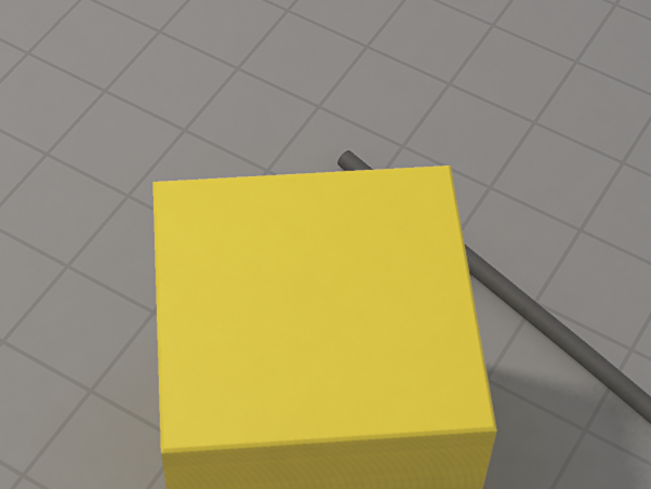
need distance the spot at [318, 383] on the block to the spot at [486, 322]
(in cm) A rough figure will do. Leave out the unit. 10
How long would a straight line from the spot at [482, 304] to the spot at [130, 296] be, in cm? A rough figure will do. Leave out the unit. 8
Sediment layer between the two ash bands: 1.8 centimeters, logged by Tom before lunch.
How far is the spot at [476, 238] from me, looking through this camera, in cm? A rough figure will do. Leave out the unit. 36
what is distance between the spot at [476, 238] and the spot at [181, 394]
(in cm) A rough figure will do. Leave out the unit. 12
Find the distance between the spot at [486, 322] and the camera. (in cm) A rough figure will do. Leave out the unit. 34
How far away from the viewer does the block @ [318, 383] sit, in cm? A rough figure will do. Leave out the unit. 25
